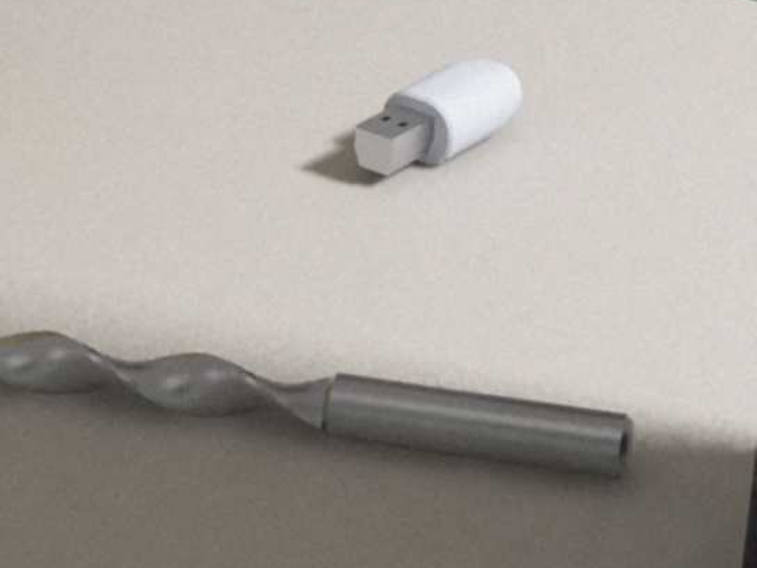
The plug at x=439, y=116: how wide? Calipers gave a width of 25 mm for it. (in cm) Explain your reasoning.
Actual size = 2.5 cm (from the question)
There's nothing to calculate: the width is 2.5 cm.
